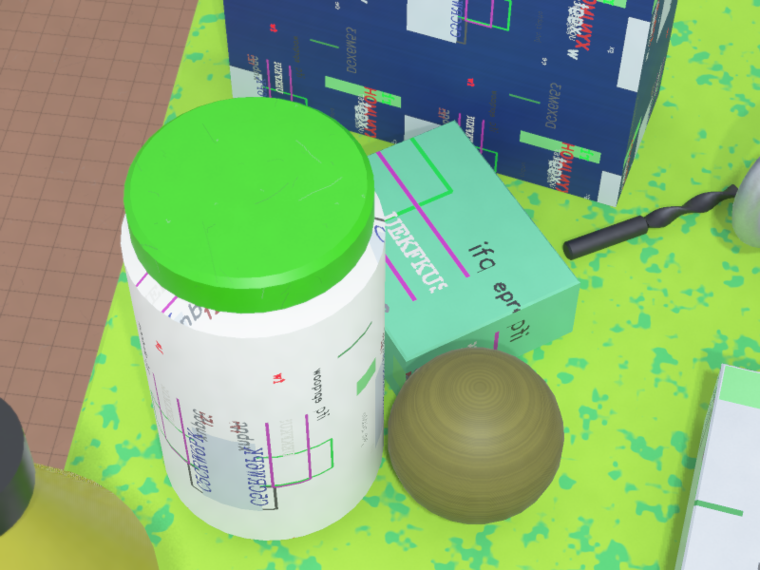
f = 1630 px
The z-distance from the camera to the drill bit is 60.4 cm.
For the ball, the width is 5.5 cm.
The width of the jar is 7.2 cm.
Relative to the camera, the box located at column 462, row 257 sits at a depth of 56.7 cm.
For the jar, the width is 7.2 cm.
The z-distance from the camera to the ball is 49.8 cm.
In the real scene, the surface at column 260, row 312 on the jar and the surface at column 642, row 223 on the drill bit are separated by 21.9 cm, point to point.
